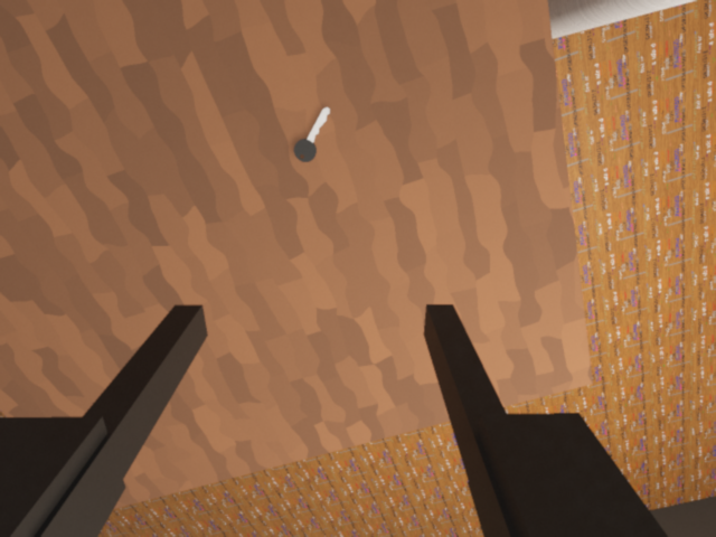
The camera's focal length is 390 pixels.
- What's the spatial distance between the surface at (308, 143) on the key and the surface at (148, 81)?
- approx 0.146 m
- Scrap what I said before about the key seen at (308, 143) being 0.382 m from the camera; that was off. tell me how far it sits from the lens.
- Approximately 0.361 m.
